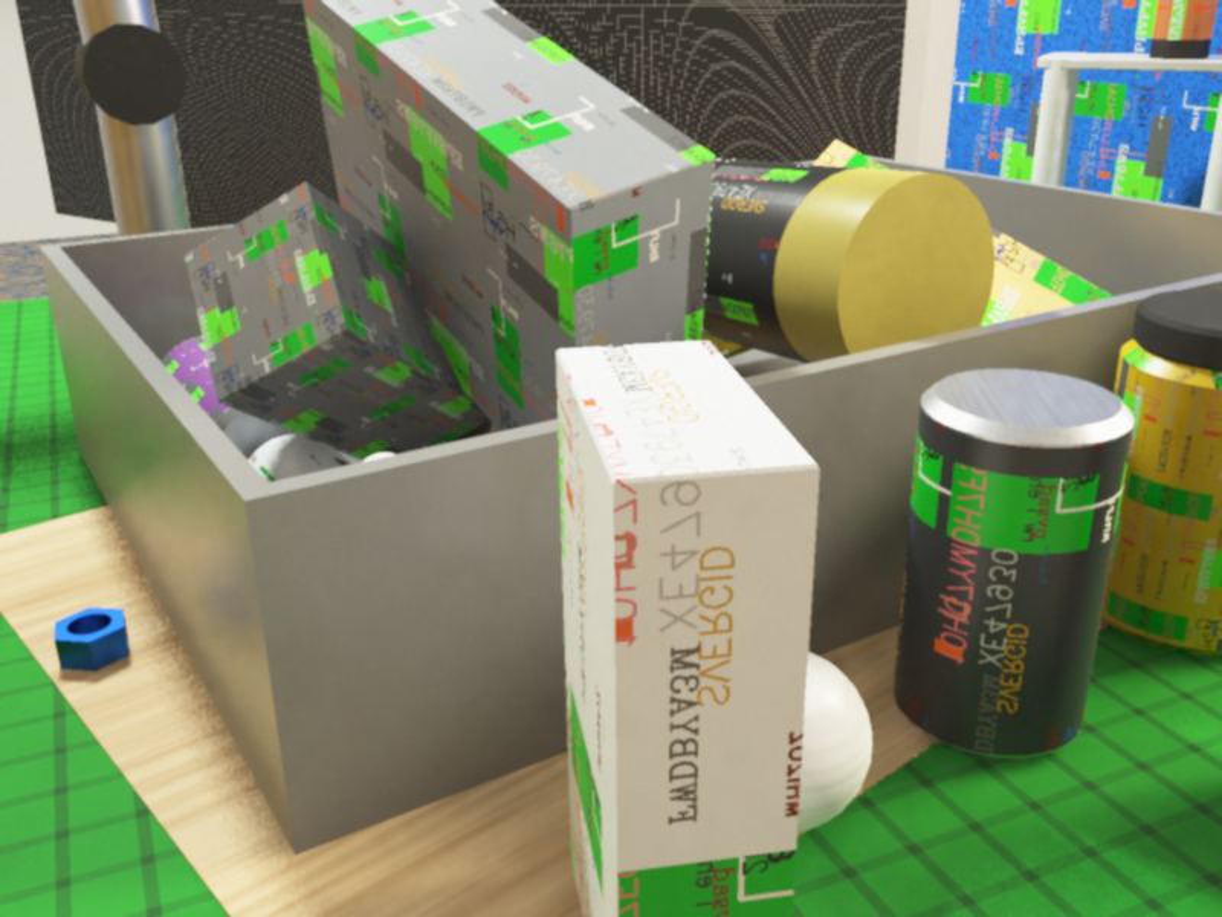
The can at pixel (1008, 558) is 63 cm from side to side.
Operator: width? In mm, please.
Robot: About 63 mm, going by the photo. Is 63 cm a typo?
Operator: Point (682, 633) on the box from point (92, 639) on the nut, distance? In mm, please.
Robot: roughly 312 mm
